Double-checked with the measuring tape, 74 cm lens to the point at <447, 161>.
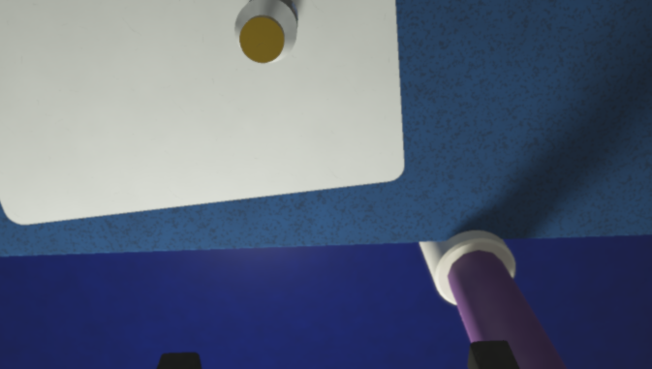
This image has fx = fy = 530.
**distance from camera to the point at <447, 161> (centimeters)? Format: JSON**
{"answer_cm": 74}

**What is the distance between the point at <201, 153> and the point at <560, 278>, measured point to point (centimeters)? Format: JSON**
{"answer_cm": 155.8}

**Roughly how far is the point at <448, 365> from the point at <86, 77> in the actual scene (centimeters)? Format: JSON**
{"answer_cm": 174.3}

